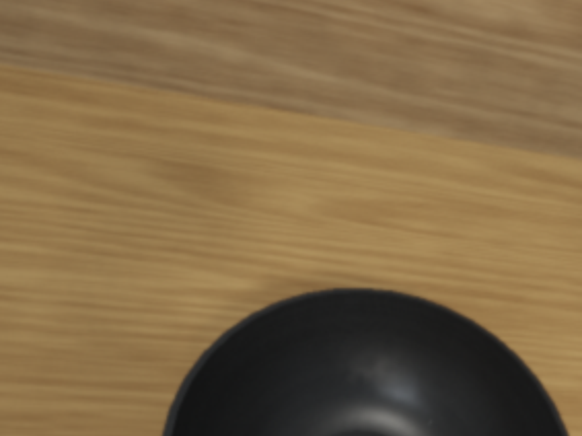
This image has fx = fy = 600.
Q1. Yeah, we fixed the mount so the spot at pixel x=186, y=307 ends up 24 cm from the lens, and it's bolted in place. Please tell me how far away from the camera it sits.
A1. 24 cm

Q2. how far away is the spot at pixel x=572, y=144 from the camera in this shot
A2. 52 cm

